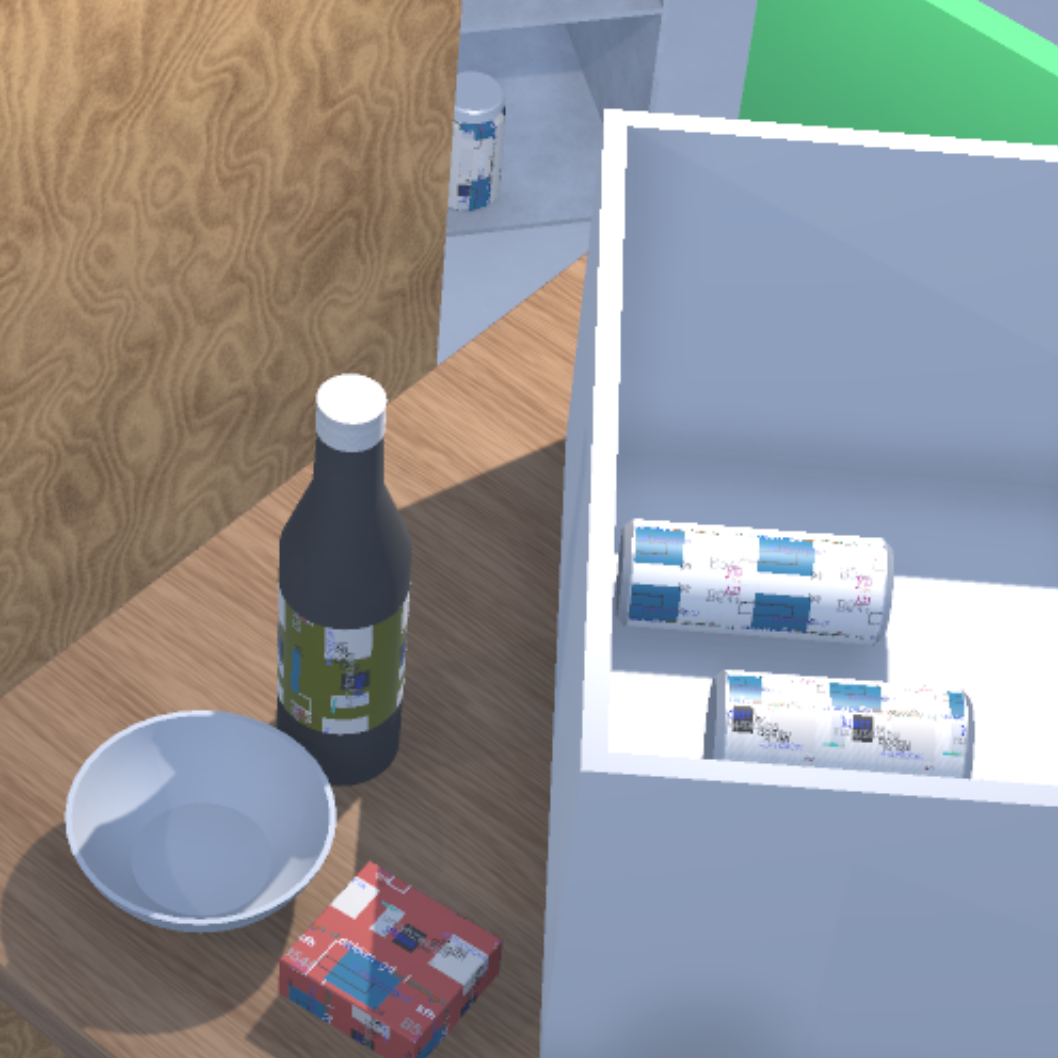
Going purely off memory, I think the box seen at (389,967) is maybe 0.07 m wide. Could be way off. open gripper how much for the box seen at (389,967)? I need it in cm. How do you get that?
Distance ≈ 143.3 cm
Edge pixels: (316, 920), (463, 1011)
Span in pixels = √((463 − 316)² + (1011 − 920)²) = 173 px
Focal length ≈ 3160 px
Actual span = distance × span in pixels / focal length = 143.3 × 173 / 3160 = 7.8 cm
